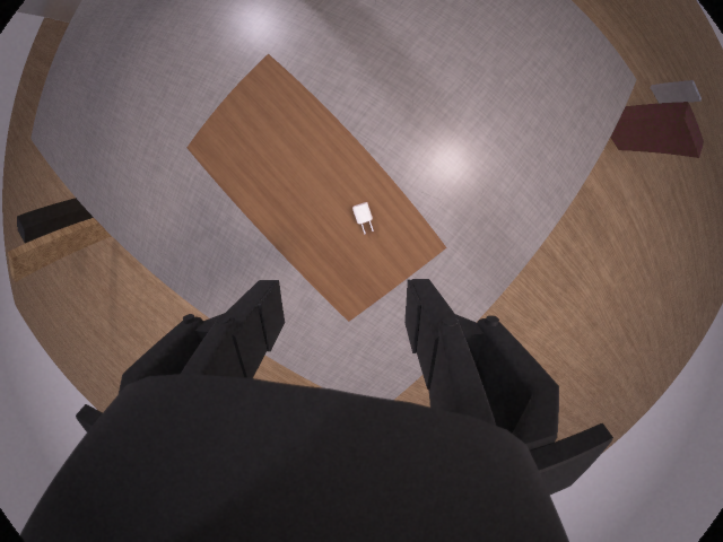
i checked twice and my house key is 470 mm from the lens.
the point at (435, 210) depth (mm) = 400
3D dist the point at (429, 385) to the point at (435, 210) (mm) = 355
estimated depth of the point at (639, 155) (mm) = 860
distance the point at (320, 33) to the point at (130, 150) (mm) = 437
